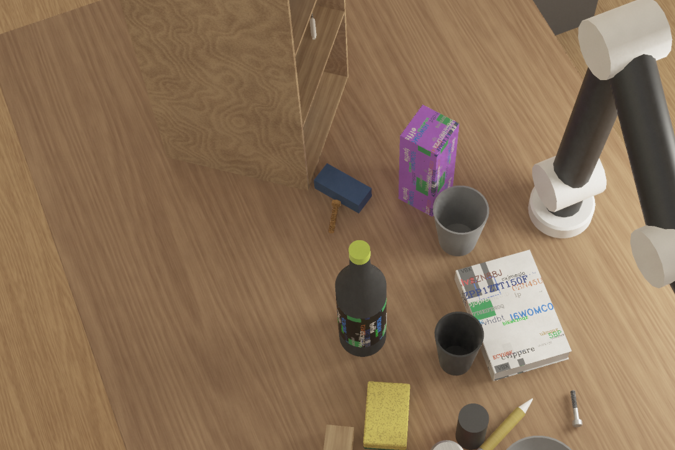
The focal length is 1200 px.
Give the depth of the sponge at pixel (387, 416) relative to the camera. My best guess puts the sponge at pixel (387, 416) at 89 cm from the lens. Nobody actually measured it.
183 cm
